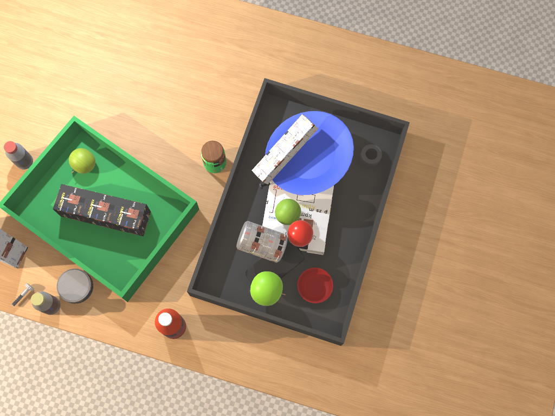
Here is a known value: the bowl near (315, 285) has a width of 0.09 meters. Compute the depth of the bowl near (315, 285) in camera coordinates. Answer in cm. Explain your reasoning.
Physical size = 9.0 cm (from the question)
Opposite edges: (297, 285), (333, 285)
Size in the image = 333 − 297 = 36 px
Focal length ≈ 710 px
Depth = focal length × physical size ÷ size in the image = 710 × 9.0 ÷ 36 = 177.5 cm
